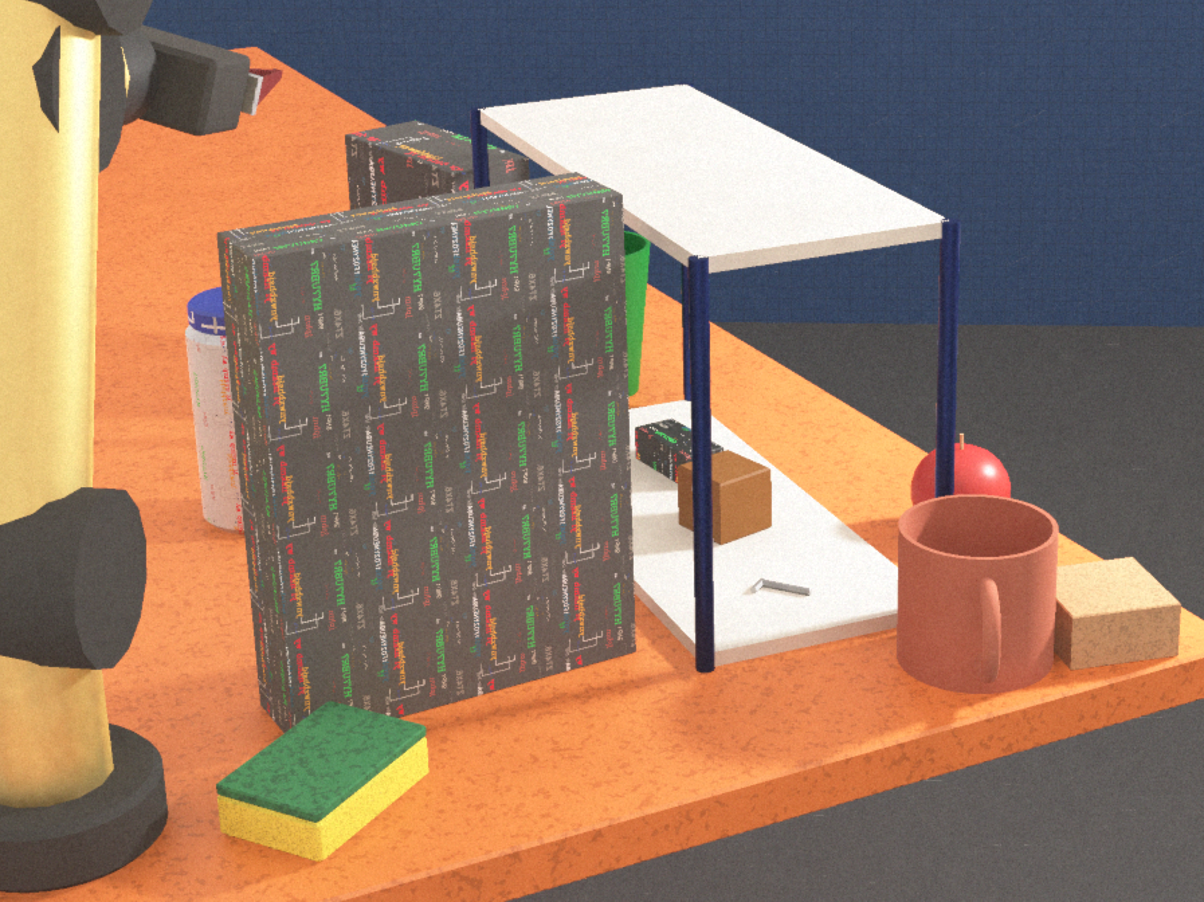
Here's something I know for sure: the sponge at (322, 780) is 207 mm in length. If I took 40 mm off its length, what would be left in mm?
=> 167 mm
